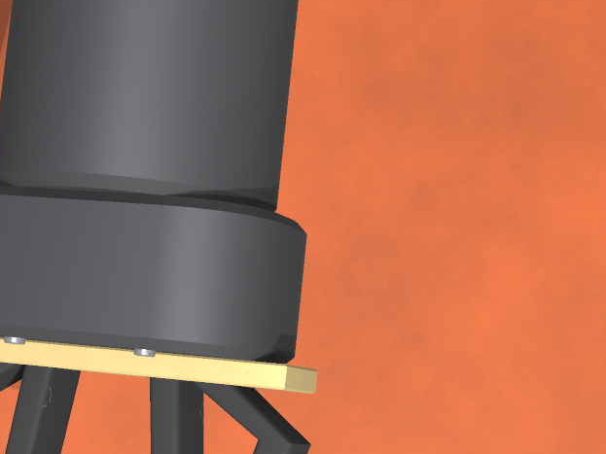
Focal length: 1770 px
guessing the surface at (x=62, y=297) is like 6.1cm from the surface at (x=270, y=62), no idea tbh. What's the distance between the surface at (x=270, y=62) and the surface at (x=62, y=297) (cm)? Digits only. 7.6
